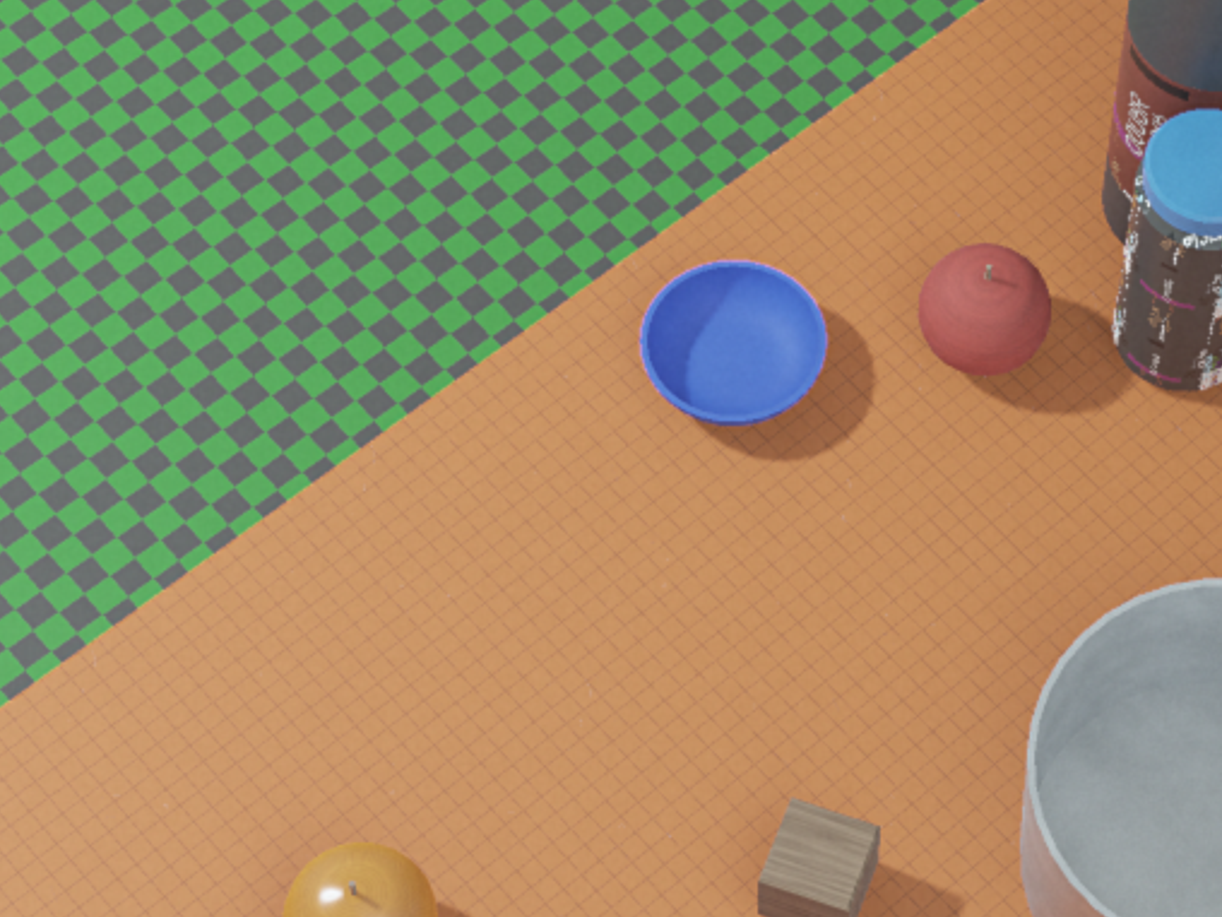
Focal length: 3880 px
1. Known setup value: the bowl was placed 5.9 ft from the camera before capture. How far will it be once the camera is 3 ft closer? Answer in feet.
2.9 ft.
